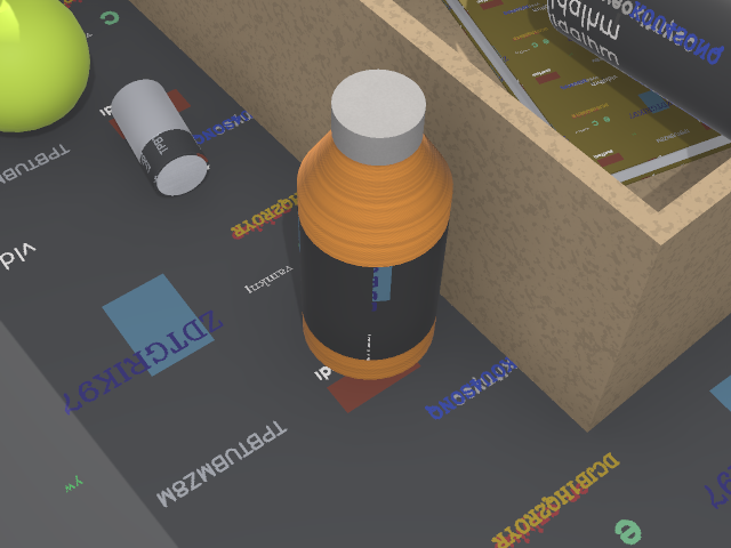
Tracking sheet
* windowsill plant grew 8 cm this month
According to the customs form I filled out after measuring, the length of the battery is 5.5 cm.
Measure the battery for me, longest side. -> 5.5 cm
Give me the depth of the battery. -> Roughly 48 cm
